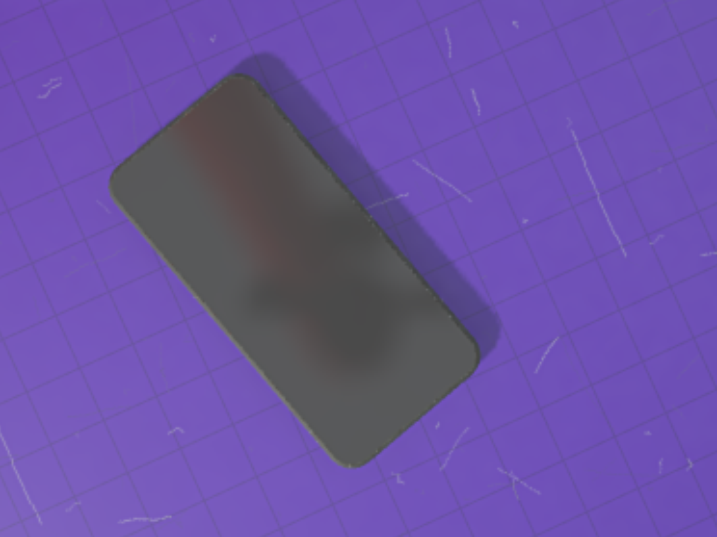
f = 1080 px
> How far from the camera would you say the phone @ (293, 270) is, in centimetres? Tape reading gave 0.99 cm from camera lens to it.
I think there's been a mix-up: it looks like 40.3 cm, not 0.99 cm.
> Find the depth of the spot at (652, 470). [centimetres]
41.4 cm
